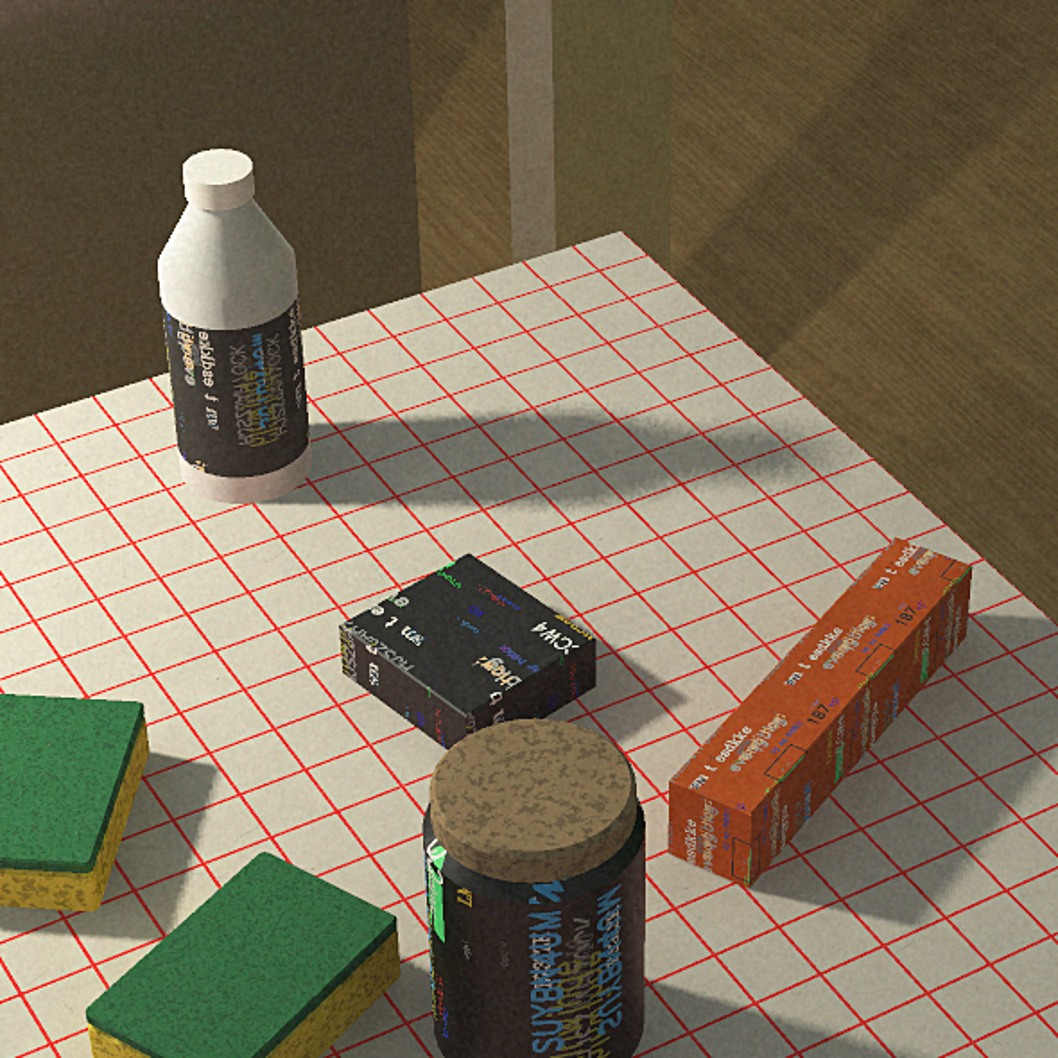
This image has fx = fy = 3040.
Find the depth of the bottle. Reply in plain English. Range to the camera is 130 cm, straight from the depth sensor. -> Using the given value, 130 cm.
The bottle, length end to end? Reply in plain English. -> 16.2 cm.
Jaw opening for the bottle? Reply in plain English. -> 5.8 cm
